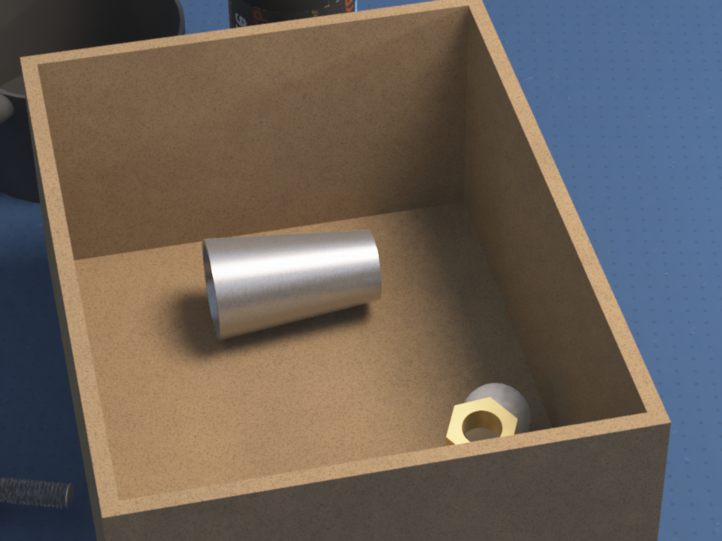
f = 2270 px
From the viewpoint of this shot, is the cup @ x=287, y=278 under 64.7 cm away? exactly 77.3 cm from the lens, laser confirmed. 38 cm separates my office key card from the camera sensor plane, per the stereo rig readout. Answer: no
